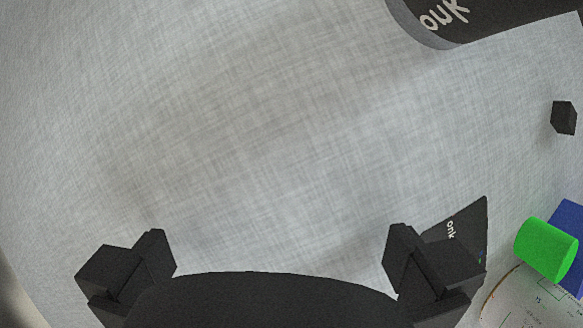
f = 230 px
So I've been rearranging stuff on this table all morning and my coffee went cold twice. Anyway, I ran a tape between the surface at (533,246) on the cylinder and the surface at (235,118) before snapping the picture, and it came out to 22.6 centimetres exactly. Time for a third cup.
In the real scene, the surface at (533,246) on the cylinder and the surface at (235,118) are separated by 22.6 centimetres, point to point.
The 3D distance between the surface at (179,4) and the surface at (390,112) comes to 12.2 centimetres.
